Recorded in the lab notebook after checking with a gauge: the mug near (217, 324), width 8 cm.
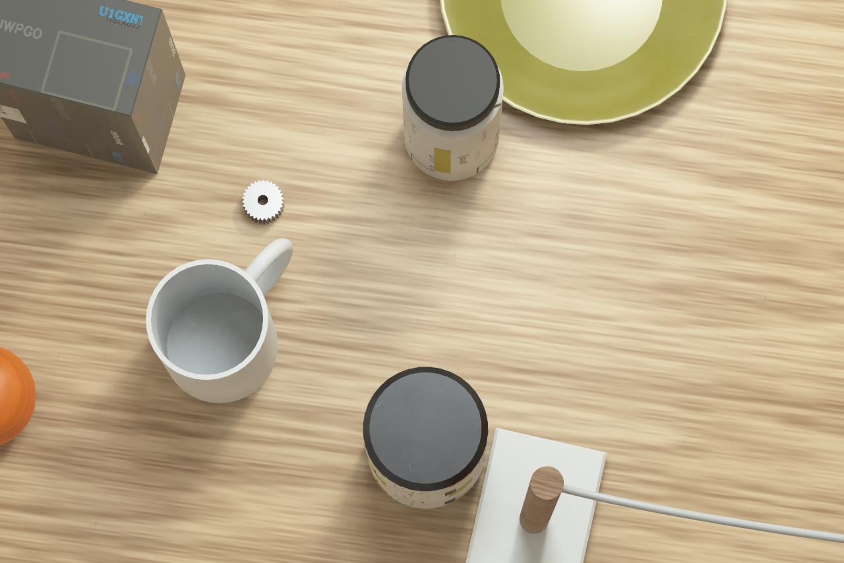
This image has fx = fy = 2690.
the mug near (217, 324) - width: 8 cm
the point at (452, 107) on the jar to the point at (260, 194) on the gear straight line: 19 cm
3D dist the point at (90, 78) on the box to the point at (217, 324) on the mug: 21 cm
